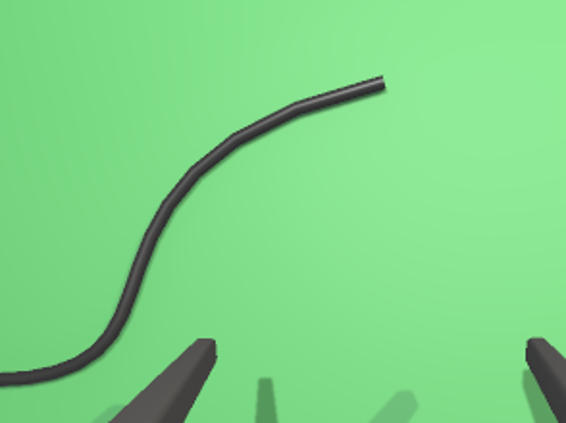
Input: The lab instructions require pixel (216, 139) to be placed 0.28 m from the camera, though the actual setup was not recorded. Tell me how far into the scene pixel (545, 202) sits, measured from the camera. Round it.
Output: Estimated at 0.16 m.
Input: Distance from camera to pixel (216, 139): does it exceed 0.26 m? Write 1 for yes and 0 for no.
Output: 0
